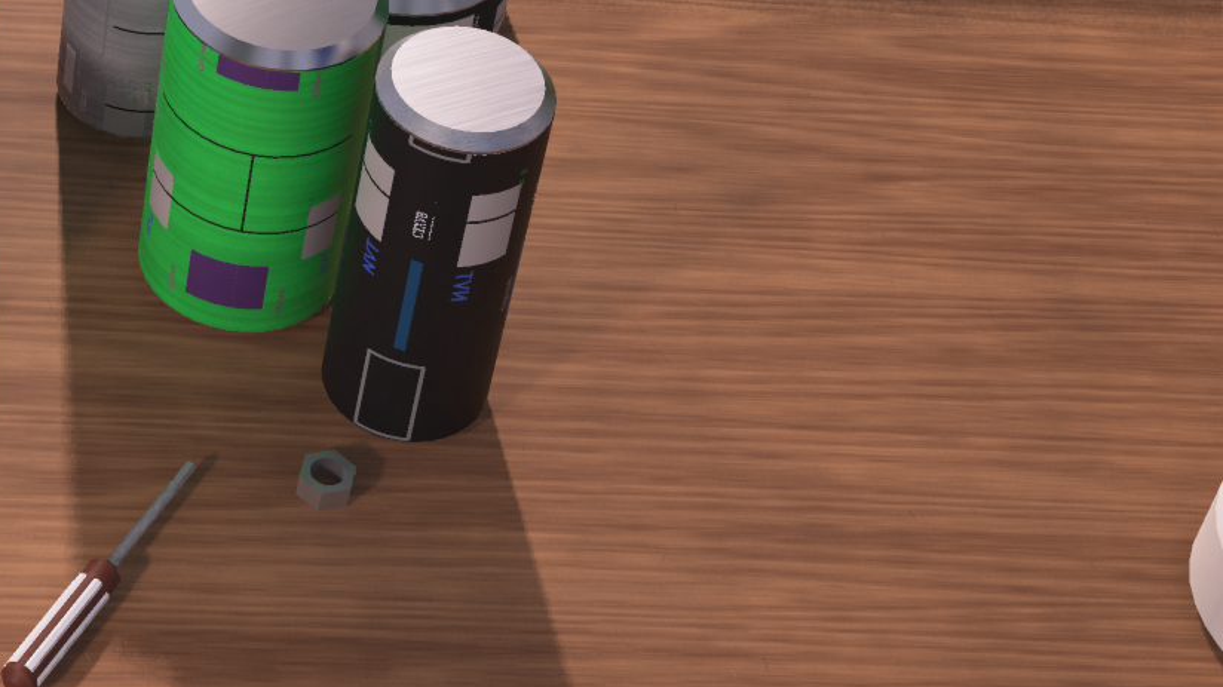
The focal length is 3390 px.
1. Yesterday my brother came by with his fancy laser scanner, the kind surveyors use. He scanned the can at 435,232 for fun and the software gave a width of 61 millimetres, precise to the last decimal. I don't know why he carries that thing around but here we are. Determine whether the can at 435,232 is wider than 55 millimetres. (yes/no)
yes
